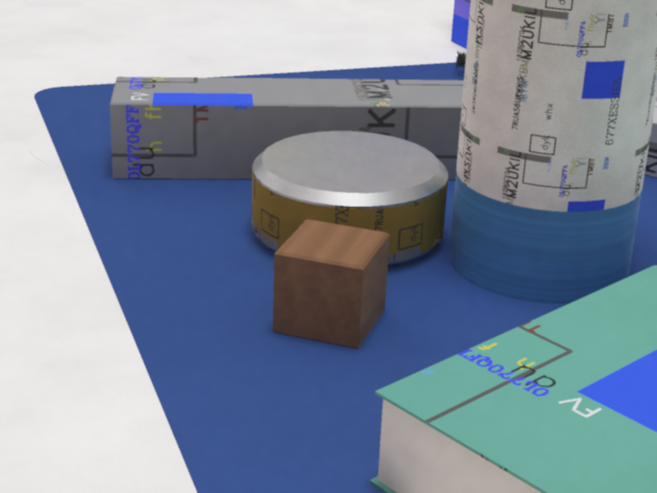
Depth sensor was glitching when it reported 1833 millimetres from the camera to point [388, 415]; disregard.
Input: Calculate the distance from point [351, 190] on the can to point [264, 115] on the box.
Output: 105 millimetres
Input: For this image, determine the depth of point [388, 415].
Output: 361 millimetres
